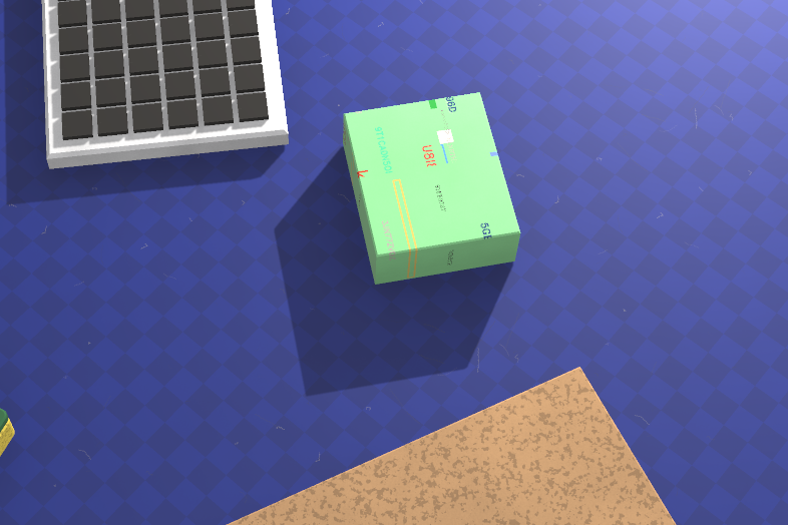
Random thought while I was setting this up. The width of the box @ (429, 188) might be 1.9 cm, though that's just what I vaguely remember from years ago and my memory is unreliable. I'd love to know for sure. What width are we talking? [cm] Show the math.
Distance from the camera ≈ 80.7 cm
Edges: (356, 199), (502, 175)
Size in the image = sqrt((502 - 356)^2 + (199 - 175)^2) = 148 px
Focal length ≈ 1570 px
Physical size = distance from the camera * size in the image / focal length = 80.7 * 148 / 1570 = 7.6 cm
